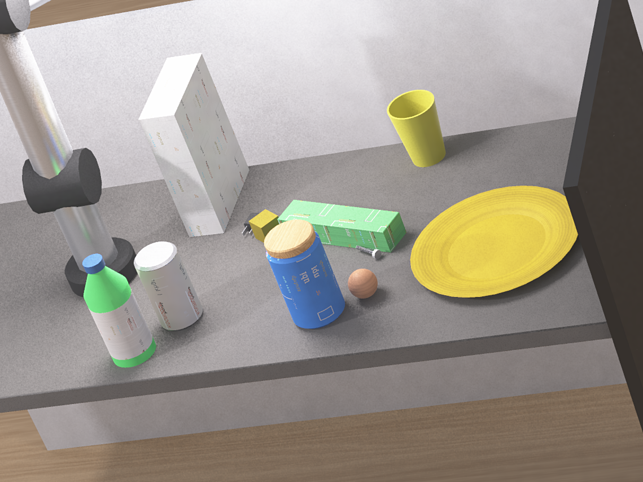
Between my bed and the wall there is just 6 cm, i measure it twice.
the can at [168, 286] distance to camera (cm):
388
